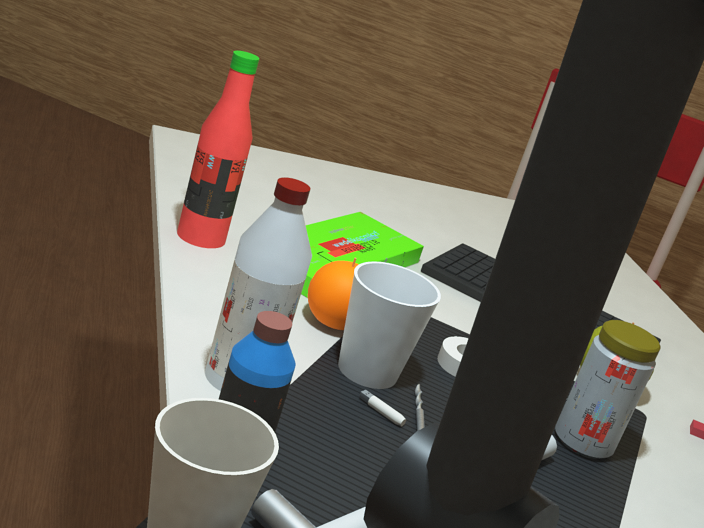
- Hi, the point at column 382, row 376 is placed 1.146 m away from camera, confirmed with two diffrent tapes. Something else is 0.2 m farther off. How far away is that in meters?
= 1.346
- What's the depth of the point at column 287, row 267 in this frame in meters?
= 0.998
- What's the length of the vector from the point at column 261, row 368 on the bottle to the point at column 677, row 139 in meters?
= 1.997
